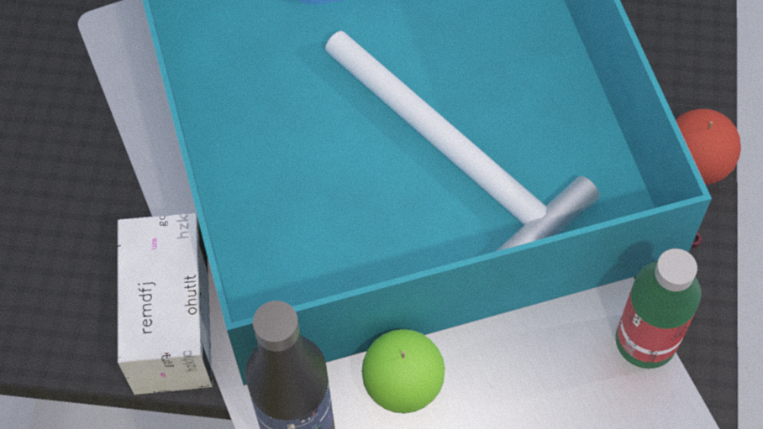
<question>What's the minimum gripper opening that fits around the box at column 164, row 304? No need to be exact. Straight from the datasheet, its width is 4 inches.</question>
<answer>4 inches</answer>
